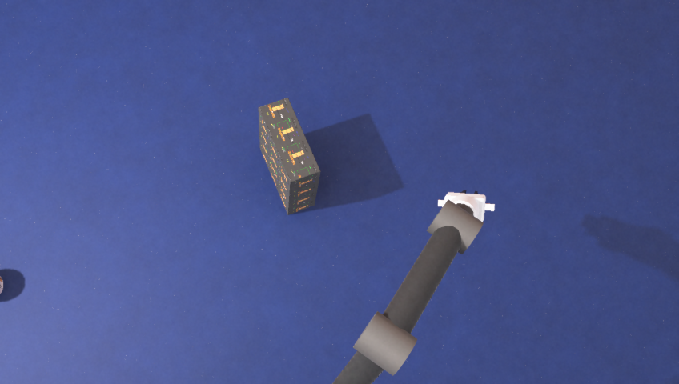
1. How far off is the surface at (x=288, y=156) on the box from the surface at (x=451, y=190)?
Around 41.8 cm
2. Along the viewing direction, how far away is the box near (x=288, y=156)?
Around 128.4 cm
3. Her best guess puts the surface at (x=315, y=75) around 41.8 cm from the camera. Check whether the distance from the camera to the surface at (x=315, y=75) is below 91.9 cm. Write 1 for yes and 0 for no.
0
